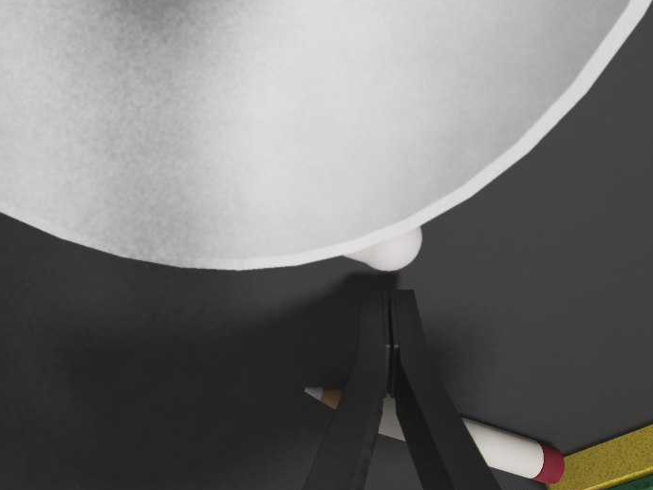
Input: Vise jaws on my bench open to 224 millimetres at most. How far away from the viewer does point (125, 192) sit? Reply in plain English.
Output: Roughly 118 millimetres from the viewpoint.
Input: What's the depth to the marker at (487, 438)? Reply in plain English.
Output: Its depth is about 214 millimetres.
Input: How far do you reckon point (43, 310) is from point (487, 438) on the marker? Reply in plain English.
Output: It comes to 184 millimetres.
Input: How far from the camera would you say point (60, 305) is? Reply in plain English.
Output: It's about 192 millimetres away.
